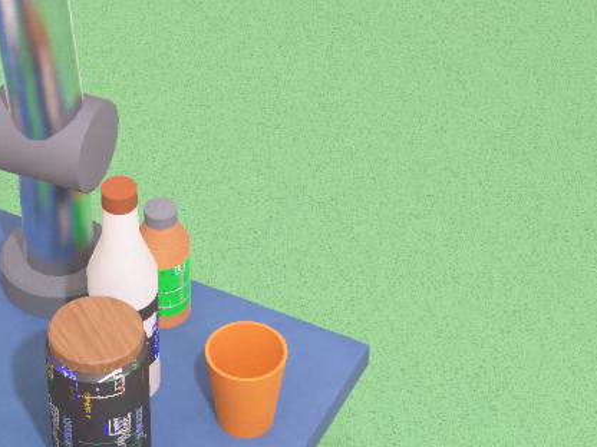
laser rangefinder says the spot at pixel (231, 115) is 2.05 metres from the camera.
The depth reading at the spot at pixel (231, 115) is 2.05 metres.
